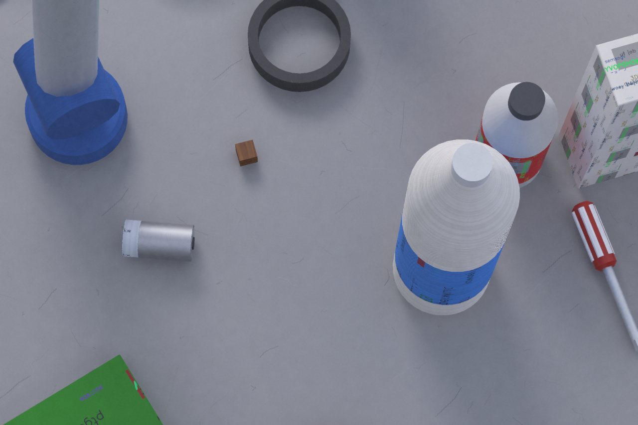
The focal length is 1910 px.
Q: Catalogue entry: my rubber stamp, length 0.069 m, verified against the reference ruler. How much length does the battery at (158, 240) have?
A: 0.06 m.
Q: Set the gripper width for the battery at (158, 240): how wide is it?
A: 0.03 m.
